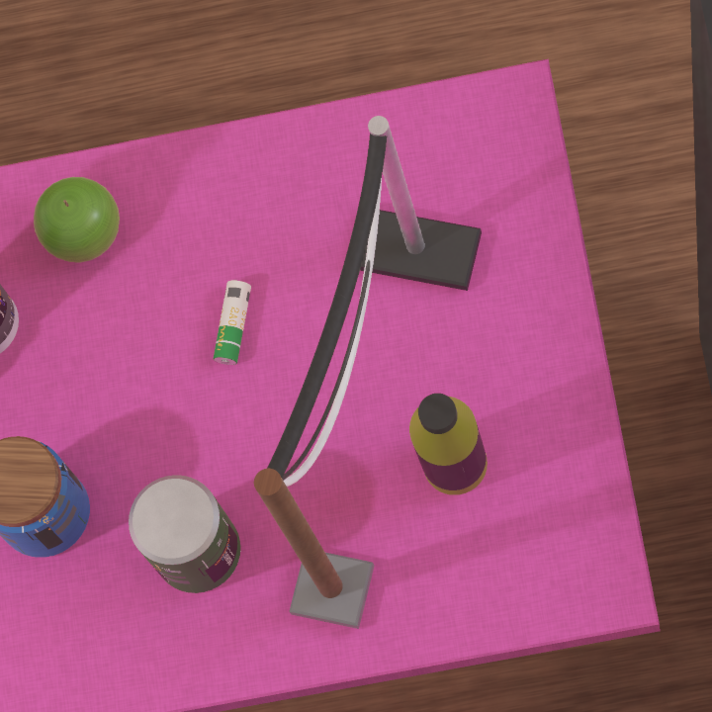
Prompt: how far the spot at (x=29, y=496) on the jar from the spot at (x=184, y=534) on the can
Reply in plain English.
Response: roughly 0.13 m

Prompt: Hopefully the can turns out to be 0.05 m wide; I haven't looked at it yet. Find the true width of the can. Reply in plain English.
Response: Somewhere near 0.07 m.

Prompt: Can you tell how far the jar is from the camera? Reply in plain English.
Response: Roughly 2.19 m from the viewpoint.

